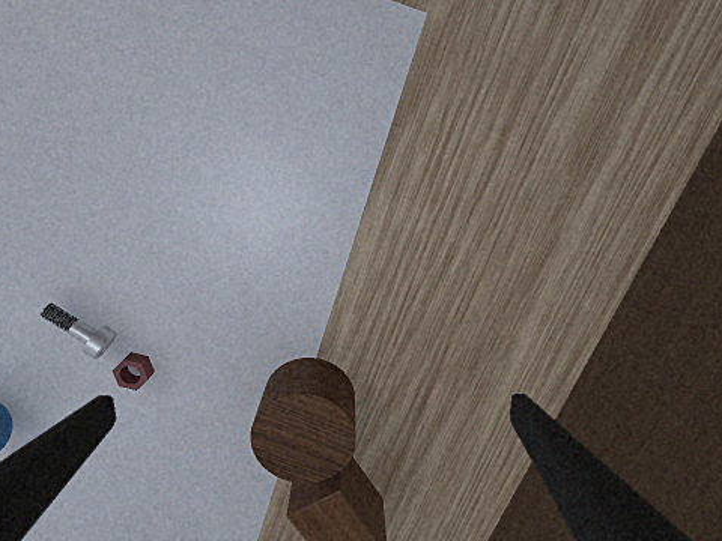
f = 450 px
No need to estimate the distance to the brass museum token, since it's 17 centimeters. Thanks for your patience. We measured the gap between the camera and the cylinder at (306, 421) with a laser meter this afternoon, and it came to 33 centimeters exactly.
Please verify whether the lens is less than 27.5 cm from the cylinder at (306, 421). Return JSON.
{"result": false}

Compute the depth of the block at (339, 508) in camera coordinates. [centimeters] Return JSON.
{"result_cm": 35.1}

